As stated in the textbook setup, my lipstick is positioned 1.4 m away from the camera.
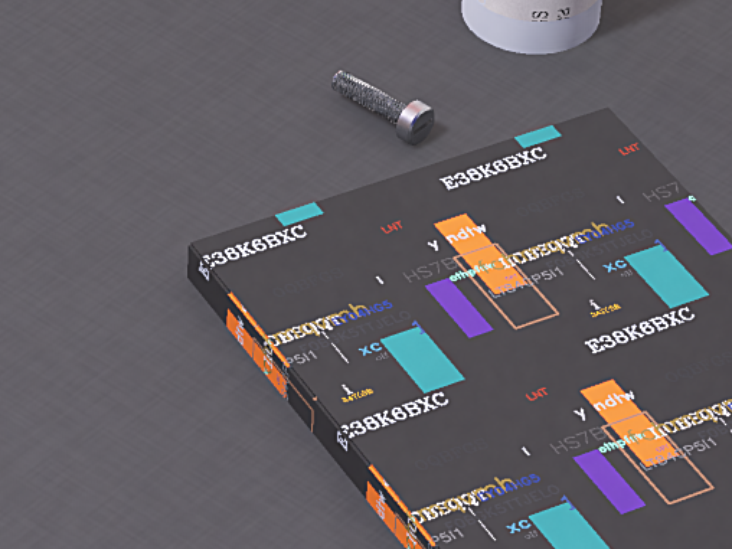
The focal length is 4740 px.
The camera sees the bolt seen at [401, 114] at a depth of 1.69 m.
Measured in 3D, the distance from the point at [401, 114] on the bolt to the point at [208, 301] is 0.11 m.
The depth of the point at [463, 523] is 1.52 m.
